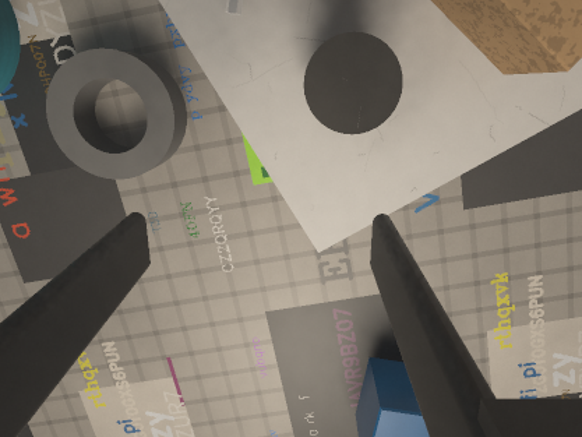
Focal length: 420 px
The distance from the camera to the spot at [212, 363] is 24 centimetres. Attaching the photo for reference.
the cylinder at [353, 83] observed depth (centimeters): 14
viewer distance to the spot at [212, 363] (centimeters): 24
